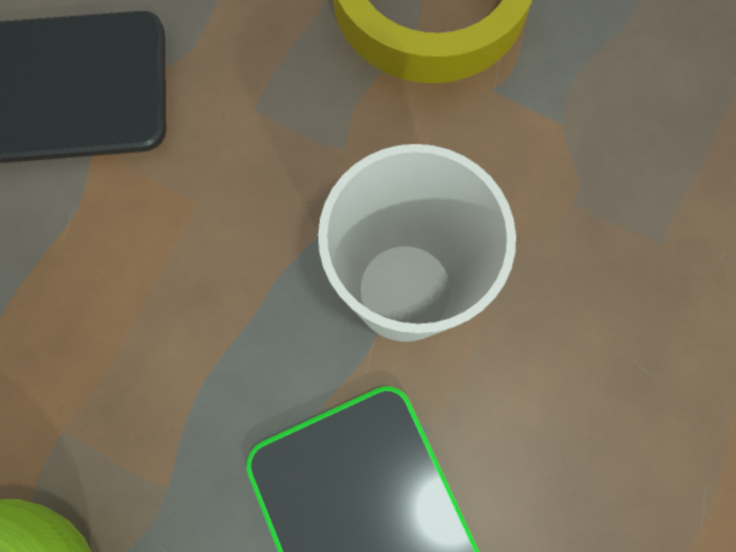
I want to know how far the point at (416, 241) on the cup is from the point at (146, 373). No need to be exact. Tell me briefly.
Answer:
Straight line: 0.14m.
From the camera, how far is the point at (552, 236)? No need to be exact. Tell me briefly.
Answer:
0.32m or so.
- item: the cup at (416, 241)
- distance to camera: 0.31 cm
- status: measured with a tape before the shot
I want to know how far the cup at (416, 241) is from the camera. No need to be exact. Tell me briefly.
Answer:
0.31 cm can't be right. It looks like about 0.31m.
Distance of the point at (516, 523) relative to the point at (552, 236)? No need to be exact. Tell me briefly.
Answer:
Straight line: 0.13m.
